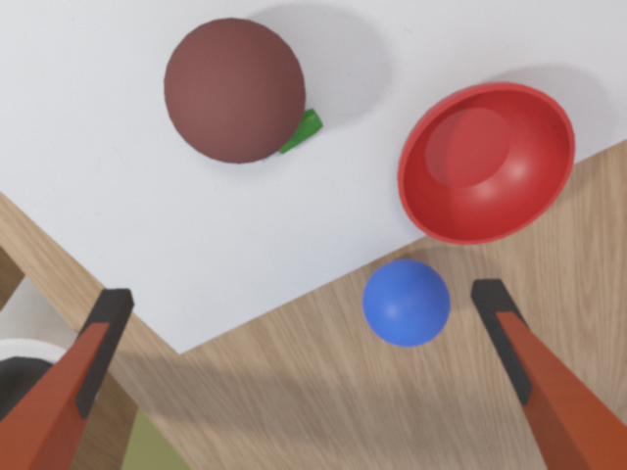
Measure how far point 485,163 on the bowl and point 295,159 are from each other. 115 millimetres
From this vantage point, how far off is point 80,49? 250 millimetres
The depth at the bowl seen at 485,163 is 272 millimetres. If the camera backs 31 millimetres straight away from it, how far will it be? 303 millimetres
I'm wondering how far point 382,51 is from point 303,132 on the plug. 55 millimetres
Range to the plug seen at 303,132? 248 millimetres
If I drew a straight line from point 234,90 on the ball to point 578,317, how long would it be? 297 millimetres
